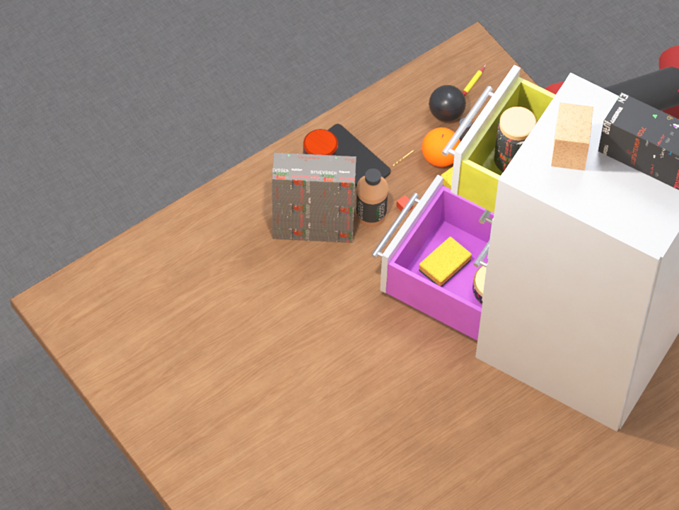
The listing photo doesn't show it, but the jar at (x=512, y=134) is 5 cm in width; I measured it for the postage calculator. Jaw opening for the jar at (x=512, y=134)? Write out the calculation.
Actual size = 5.0 cm (your figure)
So the width is 5.0 cm.
